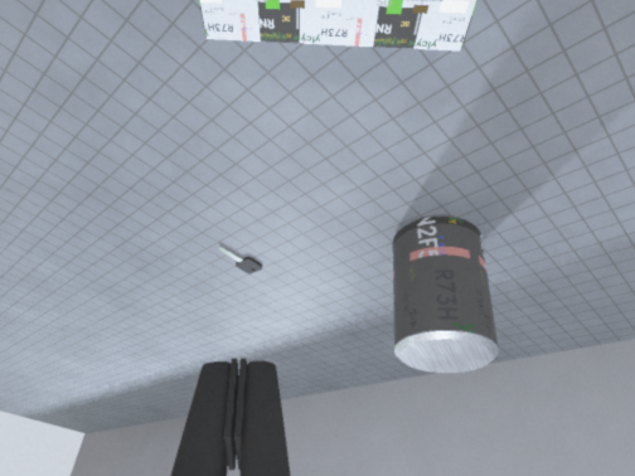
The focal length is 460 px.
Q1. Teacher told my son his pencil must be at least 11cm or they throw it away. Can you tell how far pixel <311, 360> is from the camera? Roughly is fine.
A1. 68cm

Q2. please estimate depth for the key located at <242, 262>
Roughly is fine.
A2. 46cm

